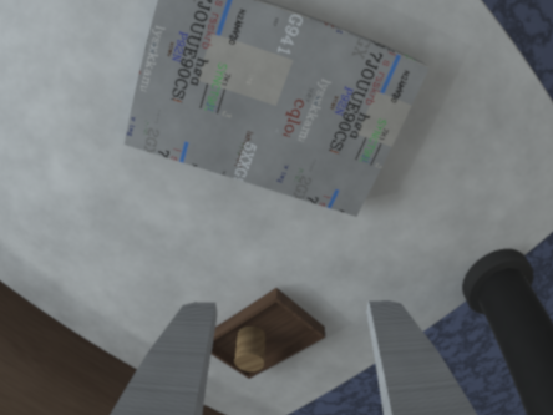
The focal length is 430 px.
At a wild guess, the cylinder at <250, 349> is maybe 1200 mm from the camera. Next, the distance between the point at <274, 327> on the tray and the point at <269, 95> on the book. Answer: 287 mm.
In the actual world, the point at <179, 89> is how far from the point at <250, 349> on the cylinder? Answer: 296 mm.
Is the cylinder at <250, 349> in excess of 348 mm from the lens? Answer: Yes.
